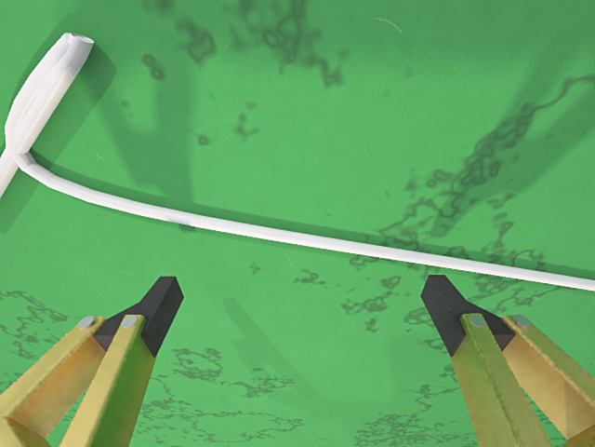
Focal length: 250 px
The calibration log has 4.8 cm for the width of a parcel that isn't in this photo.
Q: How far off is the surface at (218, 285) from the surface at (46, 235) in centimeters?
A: I'd say 8.5 cm.
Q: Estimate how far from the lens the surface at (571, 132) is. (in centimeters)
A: Close to 8.8 cm.
